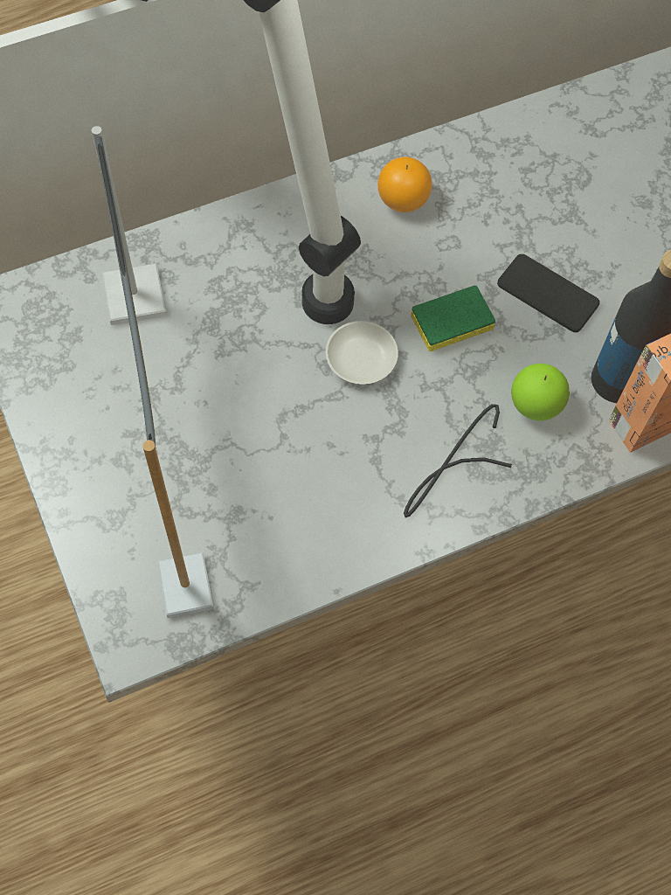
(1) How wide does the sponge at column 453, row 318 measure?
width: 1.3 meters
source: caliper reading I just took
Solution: That 1.3 meters doesn't fit this picture. I'd estimate 0.07 meters.
